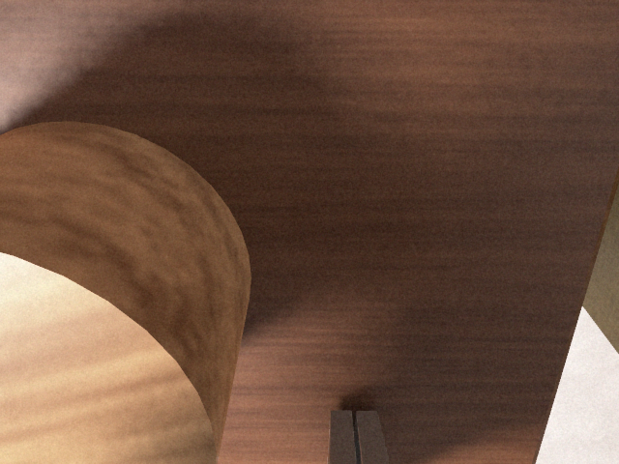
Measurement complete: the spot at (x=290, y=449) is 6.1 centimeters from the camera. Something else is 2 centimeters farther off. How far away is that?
That would be 8.1 centimeters.
